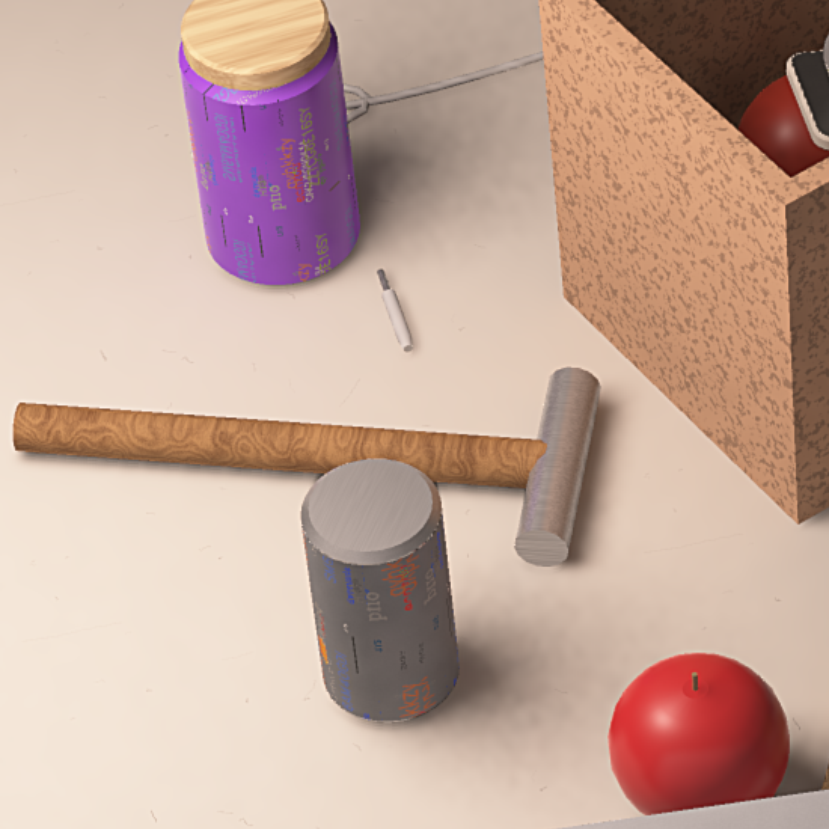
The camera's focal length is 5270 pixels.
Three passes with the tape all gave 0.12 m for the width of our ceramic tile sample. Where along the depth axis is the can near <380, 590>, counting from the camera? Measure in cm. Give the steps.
Actual size ≈ 6.5 cm
Edge pixels: (312, 598), (450, 582)
Size in the image = √((450 − 312)² + (598 − 582)²) = 139 px
Distance from the camera = focal length × actual size / size in the image = 5270 × 6.5 / 139 = 246.4 cm
